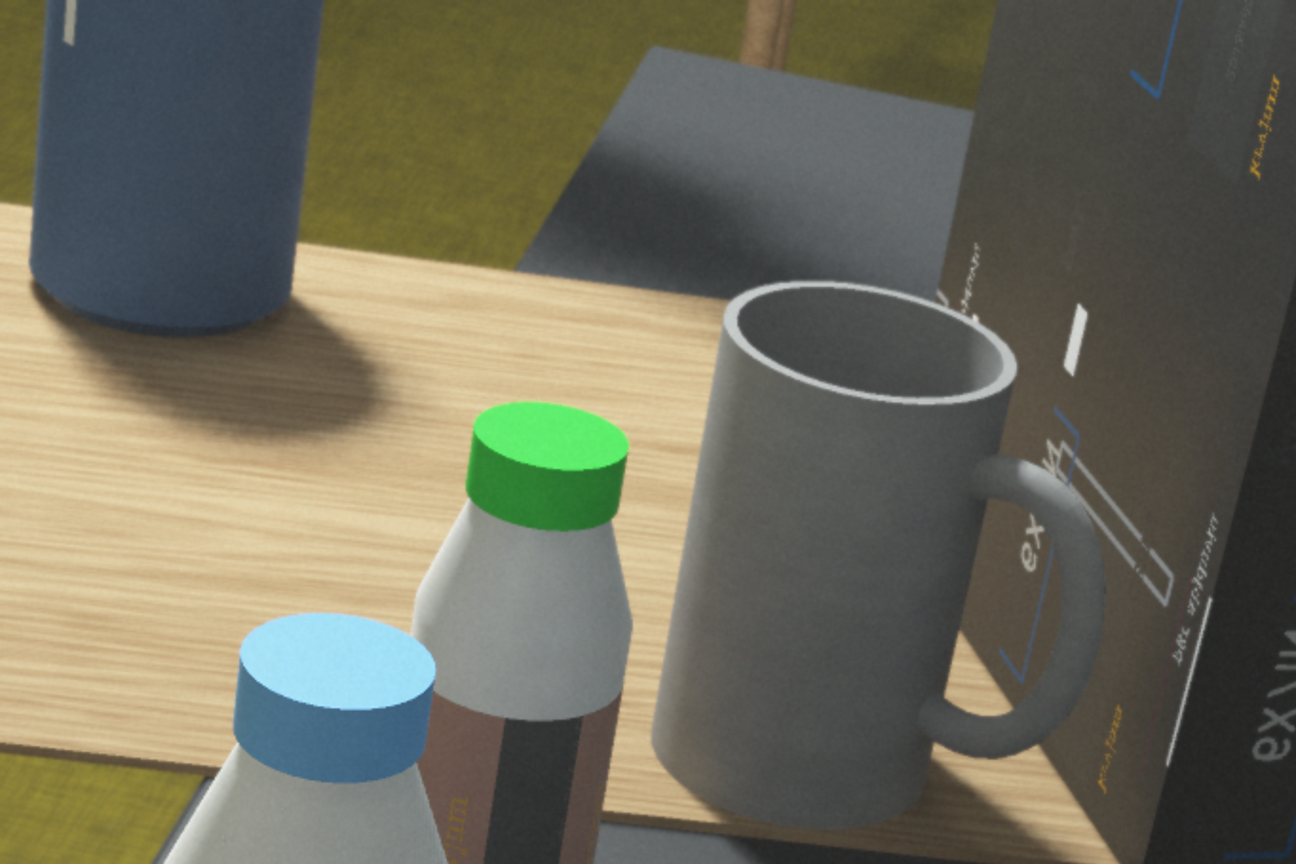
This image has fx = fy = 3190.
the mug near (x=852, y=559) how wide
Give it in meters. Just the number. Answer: 0.097
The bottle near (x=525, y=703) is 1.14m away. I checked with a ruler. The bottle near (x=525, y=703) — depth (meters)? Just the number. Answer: 1.14
